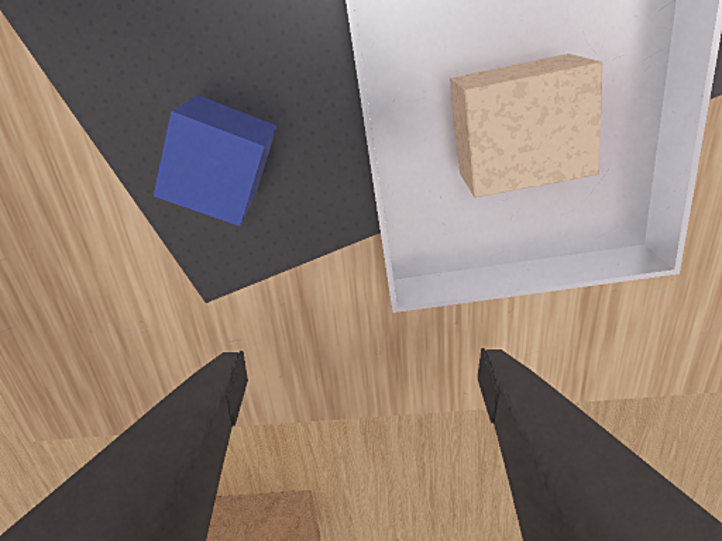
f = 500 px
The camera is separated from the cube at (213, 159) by 241 mm.
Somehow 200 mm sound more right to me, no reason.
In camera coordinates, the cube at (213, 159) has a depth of 241 mm.
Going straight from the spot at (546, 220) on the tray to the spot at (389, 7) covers 152 mm.
